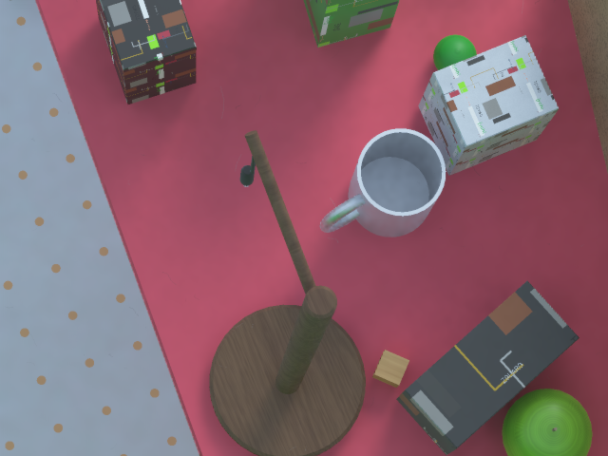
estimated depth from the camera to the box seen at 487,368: 1.79 m.
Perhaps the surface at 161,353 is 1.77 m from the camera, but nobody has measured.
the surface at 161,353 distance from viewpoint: 2.53 m.
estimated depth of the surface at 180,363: 1.85 m.
